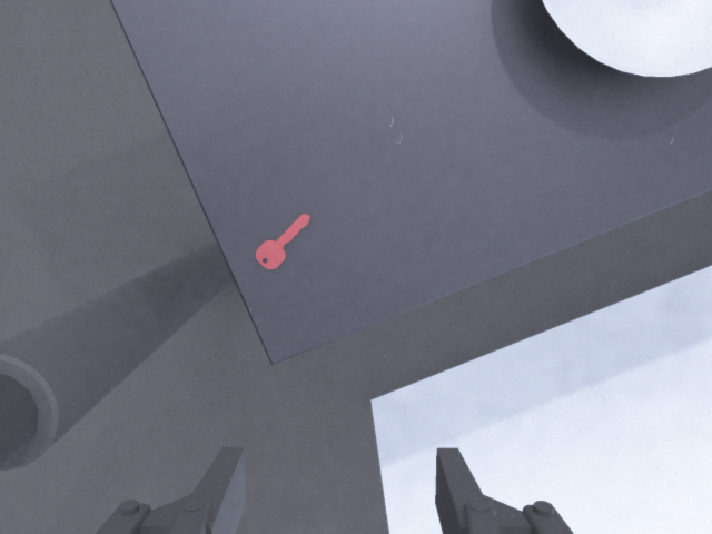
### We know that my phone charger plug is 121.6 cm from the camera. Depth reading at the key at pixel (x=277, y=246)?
The camera is 42.1 cm from the key at pixel (x=277, y=246).

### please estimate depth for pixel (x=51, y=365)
Maybe 43.4 cm.

